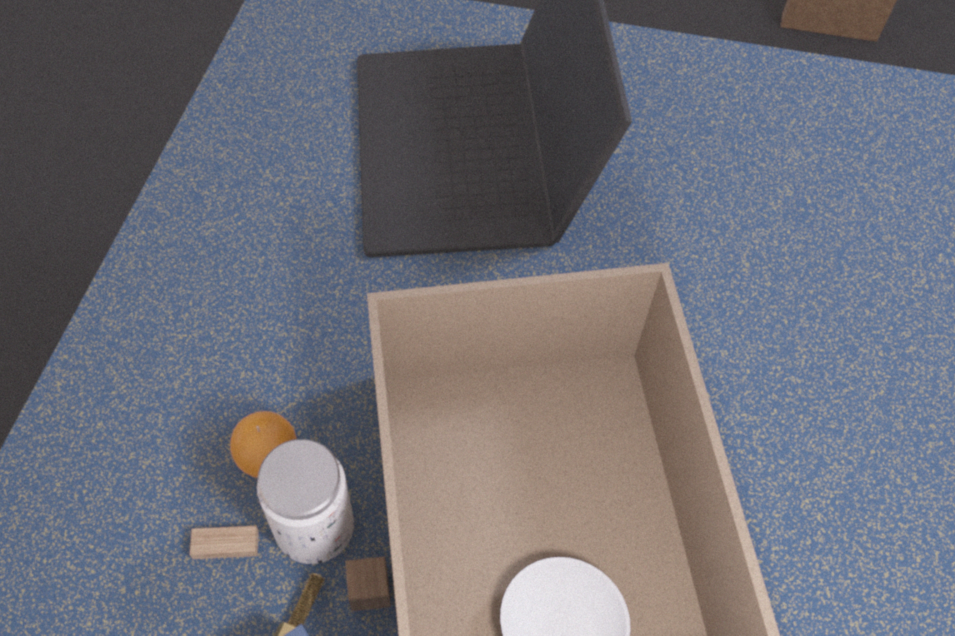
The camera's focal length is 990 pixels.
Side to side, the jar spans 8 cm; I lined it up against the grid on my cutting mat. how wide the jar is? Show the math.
Physical span ≈ 8.0 cm (given)
Answer: 8.0 cm
